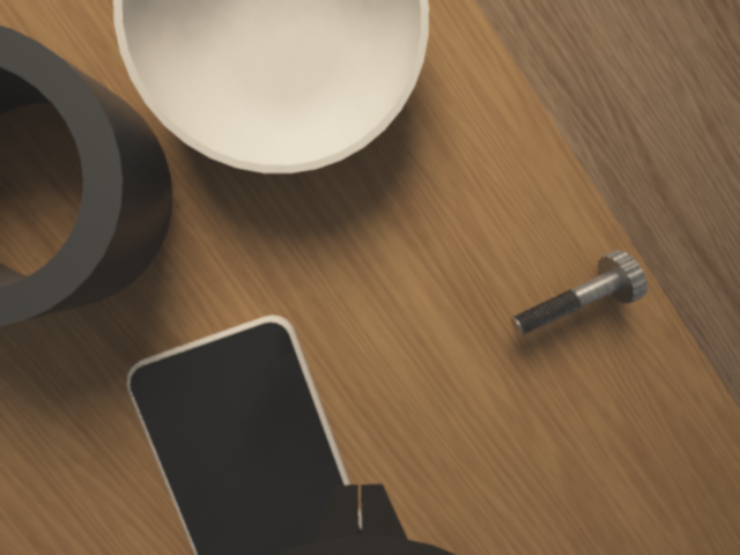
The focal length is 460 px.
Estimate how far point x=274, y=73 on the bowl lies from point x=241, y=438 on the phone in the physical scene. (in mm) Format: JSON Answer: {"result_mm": 160}
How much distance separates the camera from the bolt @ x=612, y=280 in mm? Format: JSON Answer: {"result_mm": 203}
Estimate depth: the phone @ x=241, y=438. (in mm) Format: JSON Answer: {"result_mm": 205}
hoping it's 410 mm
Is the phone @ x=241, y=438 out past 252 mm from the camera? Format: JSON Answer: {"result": false}
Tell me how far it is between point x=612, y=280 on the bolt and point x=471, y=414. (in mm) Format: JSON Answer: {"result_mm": 88}
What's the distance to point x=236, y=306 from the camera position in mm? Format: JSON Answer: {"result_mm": 209}
